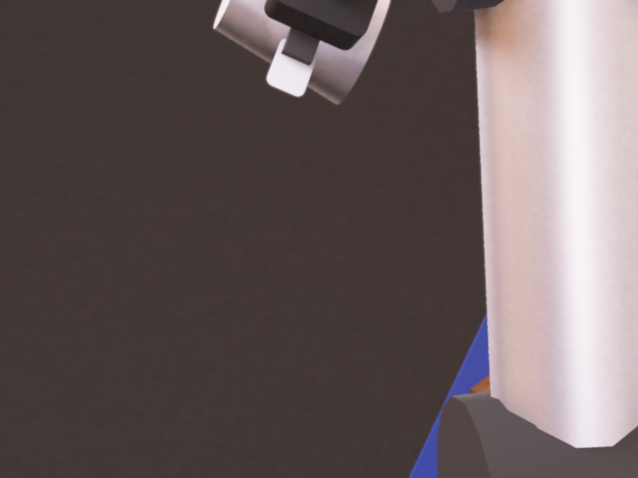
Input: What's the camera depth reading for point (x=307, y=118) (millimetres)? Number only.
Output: 3480
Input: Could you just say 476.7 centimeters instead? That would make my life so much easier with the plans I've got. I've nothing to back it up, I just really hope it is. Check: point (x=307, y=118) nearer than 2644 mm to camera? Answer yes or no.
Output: No
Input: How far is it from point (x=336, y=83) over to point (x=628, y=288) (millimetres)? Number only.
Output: 489
